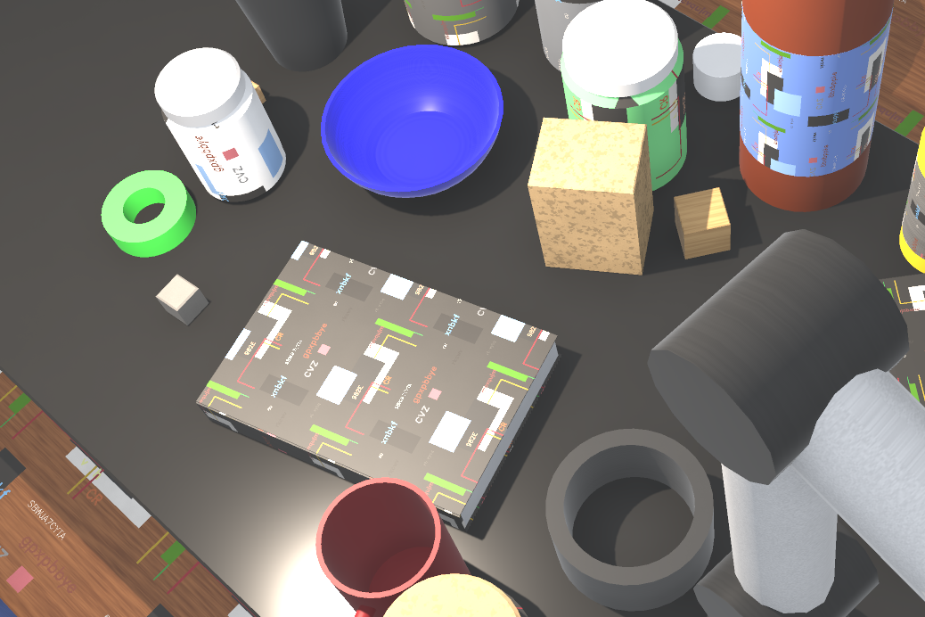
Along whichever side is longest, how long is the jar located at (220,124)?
11.1 centimetres
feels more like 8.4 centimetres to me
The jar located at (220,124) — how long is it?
11.1 centimetres
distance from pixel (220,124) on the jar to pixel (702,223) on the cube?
33.3 centimetres
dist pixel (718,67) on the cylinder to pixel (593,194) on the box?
18.3 centimetres
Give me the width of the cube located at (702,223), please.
3.4 centimetres
